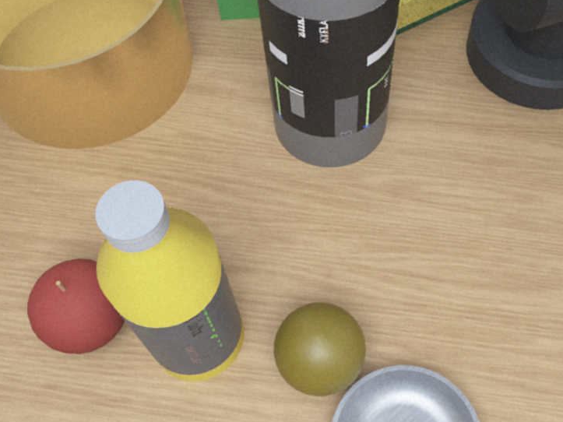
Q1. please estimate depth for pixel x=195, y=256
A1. Roughly 13.7 inches

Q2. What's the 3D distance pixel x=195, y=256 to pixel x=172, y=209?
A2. Roughly 1.1 inches

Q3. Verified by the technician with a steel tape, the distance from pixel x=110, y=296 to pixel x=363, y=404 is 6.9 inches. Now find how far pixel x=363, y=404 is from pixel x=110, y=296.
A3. 6.9 inches

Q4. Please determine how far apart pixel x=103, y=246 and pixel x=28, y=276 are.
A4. Roughly 6.8 inches

